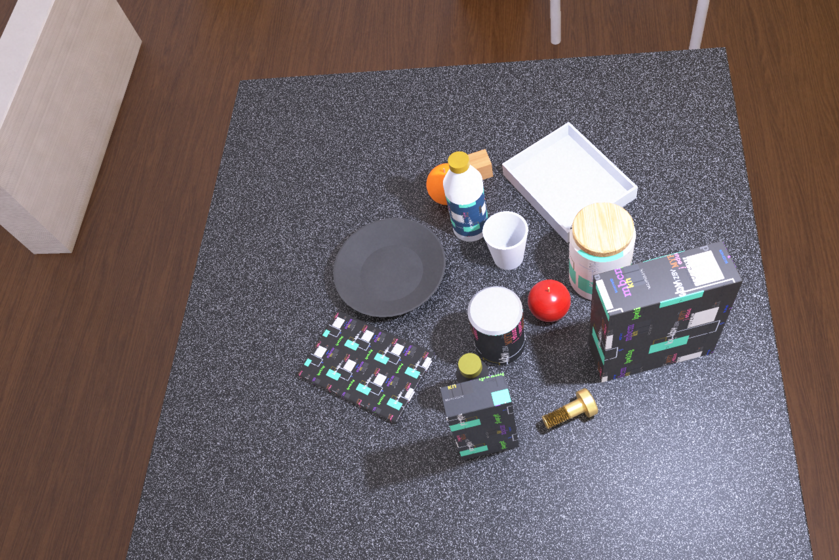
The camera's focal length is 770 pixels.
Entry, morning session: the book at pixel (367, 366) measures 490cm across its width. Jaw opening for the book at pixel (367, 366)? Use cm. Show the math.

490cm can't be right, so I'll go by the picture.
Depth: about 113.4 cm
Endpoints: (348, 401), (383, 330)
Span in the image = sqrt((383 - 348)^2 + (401 - 330)^2) = 79 px
Physical span = depth * span in the image / focal length = 113.4 * 79 / 770 = 11.6 cm
